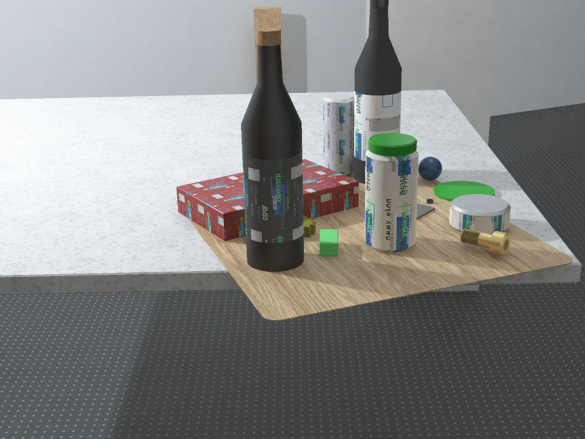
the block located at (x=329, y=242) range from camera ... 113.1cm
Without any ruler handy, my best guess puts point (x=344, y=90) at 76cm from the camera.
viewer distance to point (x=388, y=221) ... 112.3cm
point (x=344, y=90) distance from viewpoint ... 420.6cm
